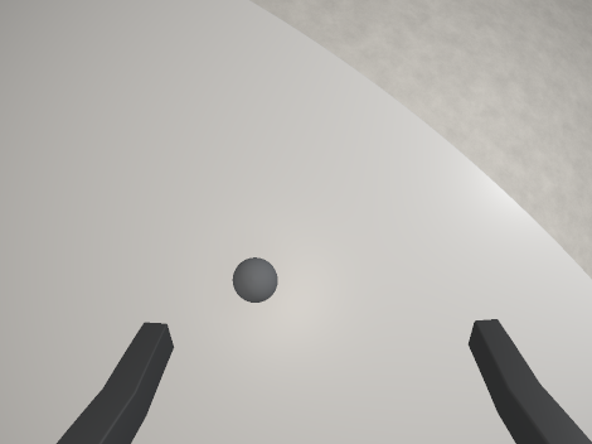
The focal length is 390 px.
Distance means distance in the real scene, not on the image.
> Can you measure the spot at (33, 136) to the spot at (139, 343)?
41.4 cm.
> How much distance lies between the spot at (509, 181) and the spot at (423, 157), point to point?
80.3 cm.
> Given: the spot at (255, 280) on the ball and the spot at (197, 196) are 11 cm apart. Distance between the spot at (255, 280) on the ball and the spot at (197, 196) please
11 cm.
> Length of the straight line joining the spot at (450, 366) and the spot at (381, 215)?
16.2 cm.
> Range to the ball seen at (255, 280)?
31.2 cm.
